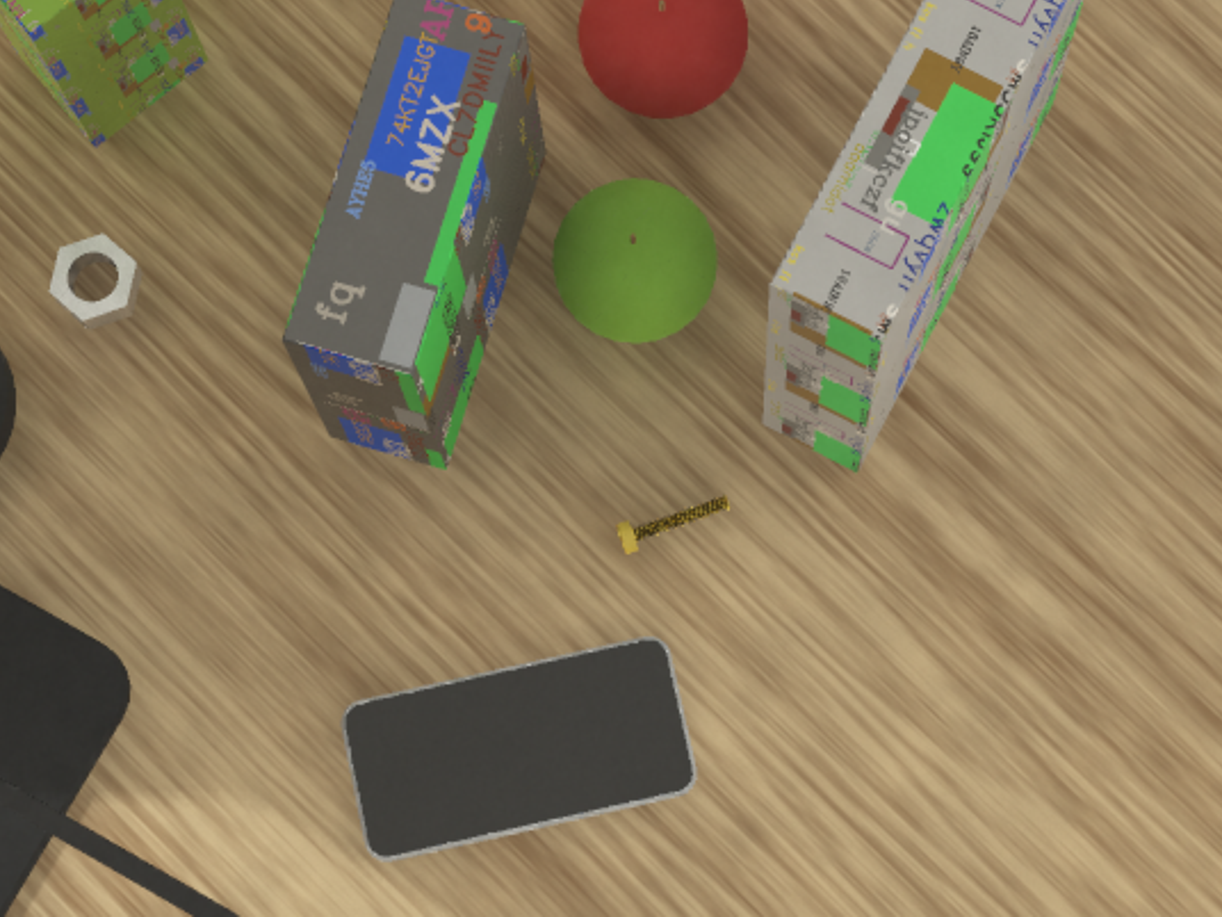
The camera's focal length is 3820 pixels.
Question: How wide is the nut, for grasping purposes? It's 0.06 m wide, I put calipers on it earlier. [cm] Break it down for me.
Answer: Actual size = 6.0 cm (as stated)
Answer: 6.0 cm
